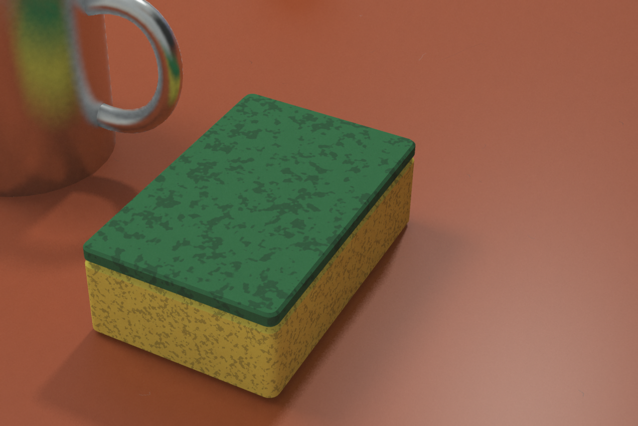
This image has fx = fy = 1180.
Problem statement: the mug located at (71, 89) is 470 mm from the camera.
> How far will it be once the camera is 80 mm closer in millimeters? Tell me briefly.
Going by the figure you gave, it's 390 mm.
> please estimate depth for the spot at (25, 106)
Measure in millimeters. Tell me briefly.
The depth is 462 mm.
